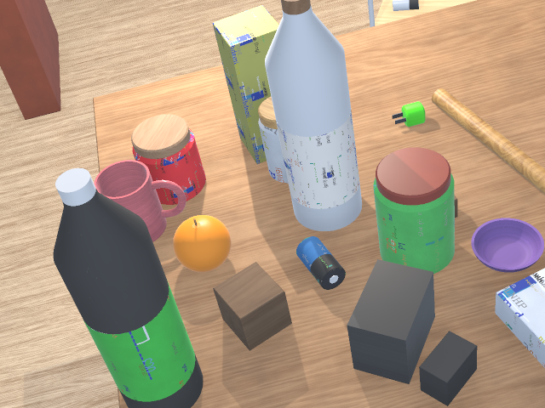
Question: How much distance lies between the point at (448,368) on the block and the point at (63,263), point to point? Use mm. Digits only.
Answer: 385

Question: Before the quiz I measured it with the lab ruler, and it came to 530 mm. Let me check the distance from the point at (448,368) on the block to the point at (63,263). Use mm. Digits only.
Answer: 530

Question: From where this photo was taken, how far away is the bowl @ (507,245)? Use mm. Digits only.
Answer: 1343

